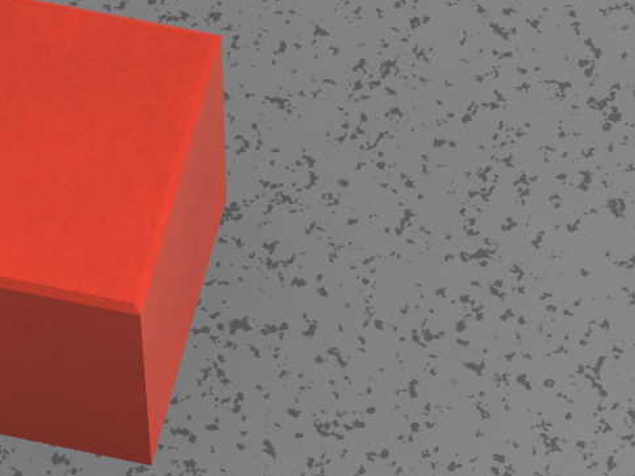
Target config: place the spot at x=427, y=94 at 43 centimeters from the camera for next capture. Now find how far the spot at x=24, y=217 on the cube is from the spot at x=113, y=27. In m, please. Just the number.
0.023
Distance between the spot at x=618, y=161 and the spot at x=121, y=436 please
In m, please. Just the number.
0.064
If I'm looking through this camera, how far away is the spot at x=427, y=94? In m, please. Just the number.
0.389
